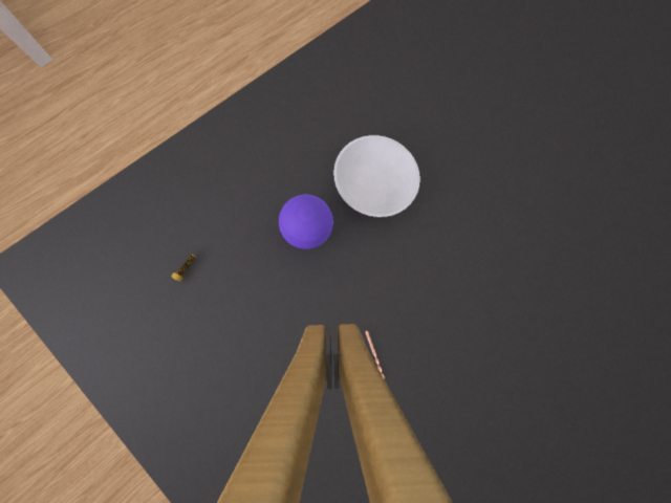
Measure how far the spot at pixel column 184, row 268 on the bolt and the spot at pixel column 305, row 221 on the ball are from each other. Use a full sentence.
The Euclidean distance from the spot at pixel column 184, row 268 on the bolt to the spot at pixel column 305, row 221 on the ball measures 0.166m.
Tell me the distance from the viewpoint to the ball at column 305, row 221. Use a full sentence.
The ball at column 305, row 221 has a depth from the camera of 0.344m.
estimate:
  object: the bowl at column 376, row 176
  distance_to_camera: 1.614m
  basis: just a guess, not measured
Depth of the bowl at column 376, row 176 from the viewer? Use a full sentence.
The depth at the bowl at column 376, row 176 is 0.432m.
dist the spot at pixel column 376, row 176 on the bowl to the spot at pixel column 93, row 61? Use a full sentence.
The spot at pixel column 376, row 176 on the bowl and the spot at pixel column 93, row 61 are 1.34m apart.
